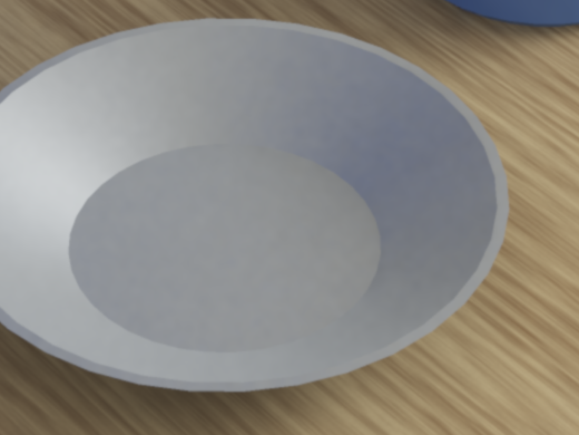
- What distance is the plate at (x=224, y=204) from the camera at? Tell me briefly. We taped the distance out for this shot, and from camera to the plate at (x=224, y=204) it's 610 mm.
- That's 610 mm.
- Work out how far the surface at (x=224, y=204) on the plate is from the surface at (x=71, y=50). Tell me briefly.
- Straight line: 50 mm.
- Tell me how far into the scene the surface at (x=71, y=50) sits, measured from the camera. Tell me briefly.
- The camera is 626 mm from the surface at (x=71, y=50).
